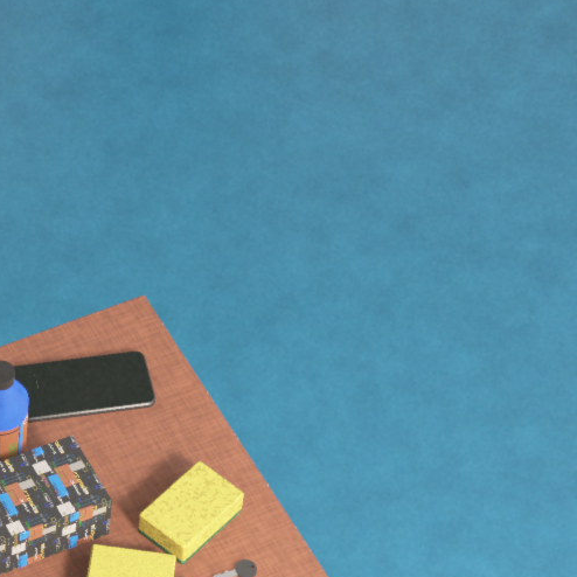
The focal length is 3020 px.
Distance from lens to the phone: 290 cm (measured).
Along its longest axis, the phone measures 12 cm.
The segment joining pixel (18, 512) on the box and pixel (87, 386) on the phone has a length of 20 cm.
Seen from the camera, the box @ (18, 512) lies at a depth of 275 cm.
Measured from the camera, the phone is 290 cm away.
